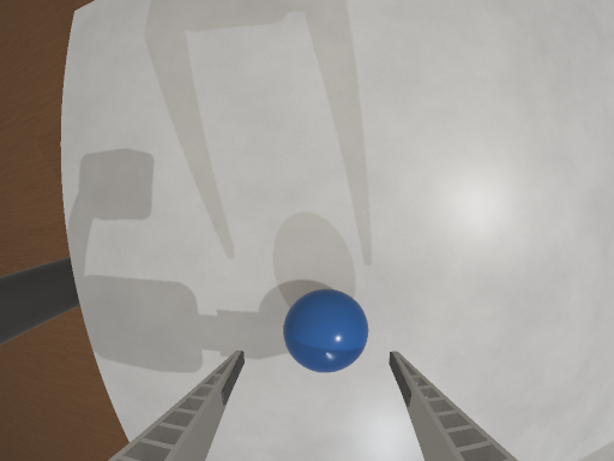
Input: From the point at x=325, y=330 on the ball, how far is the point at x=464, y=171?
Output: 0.114 m
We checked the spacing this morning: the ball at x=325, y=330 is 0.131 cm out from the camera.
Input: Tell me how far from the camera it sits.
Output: 0.131 cm can't be right. It looks like about 0.131 m.
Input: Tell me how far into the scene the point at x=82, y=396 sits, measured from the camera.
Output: 1.133 m
